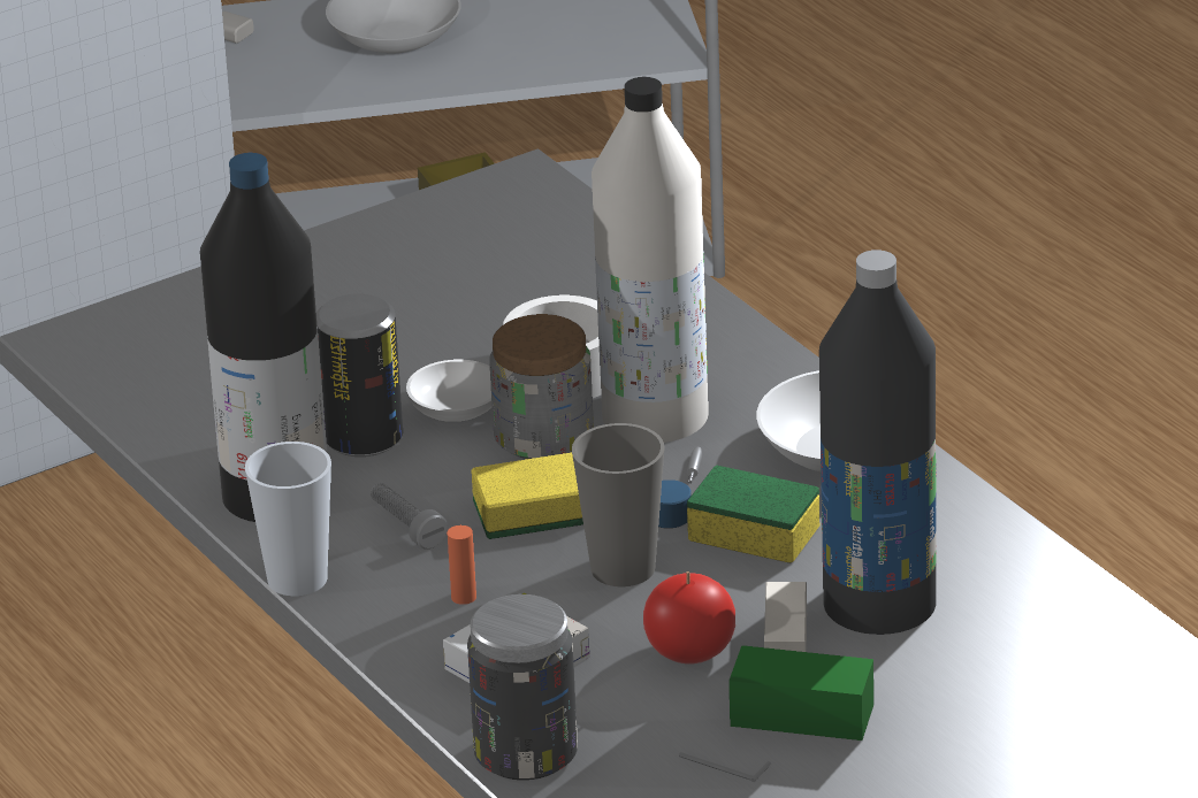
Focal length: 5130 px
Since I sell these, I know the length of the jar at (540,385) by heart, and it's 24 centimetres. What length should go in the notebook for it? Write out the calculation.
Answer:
Real span ≈ 24.0 cm (from the question)
Answer: 24.0 cm
